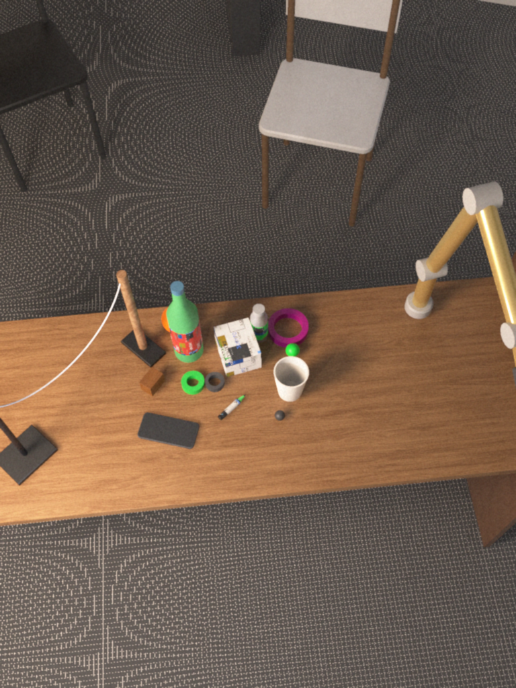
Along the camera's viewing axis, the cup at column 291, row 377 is 6 feet out.
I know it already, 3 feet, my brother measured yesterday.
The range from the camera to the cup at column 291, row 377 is 3 feet.
